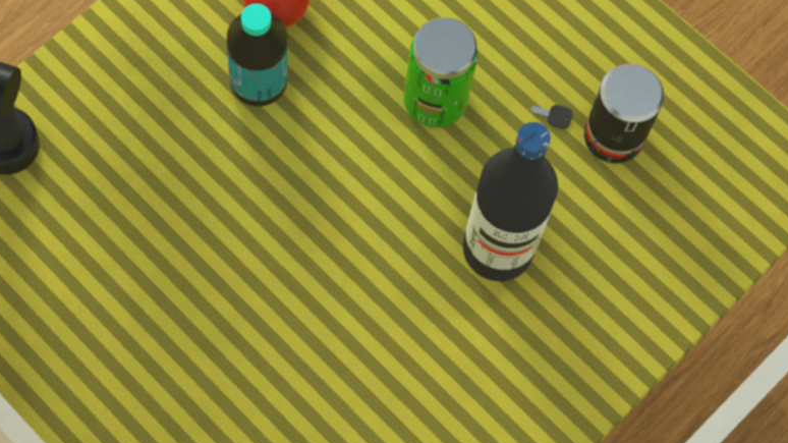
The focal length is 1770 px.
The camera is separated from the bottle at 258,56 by 1.84 m.
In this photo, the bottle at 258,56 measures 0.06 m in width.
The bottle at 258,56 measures 0.06 m across.
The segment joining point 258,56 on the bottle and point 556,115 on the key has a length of 0.34 m.
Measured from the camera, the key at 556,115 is 1.89 m away.
